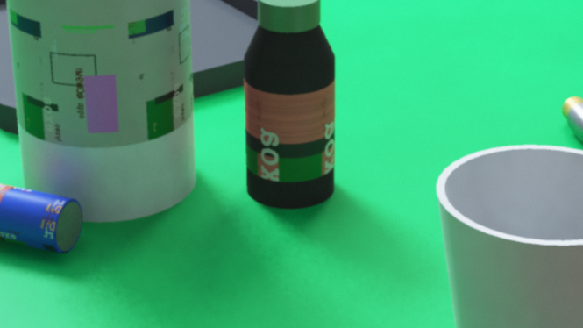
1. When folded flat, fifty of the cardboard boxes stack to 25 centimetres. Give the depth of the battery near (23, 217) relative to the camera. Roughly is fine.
70 centimetres
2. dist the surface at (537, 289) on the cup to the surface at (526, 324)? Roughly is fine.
2 centimetres
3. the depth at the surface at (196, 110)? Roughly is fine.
85 centimetres
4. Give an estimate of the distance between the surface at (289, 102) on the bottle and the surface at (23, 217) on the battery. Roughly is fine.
14 centimetres
